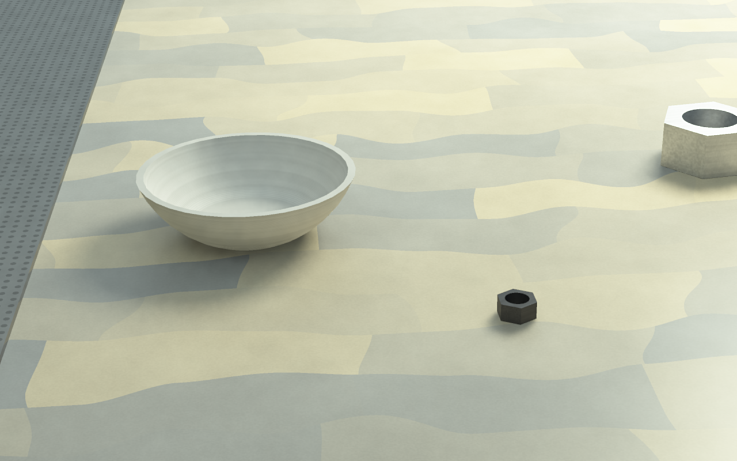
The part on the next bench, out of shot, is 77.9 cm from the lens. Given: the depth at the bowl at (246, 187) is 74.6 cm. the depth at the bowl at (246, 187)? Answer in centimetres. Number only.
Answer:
74.6
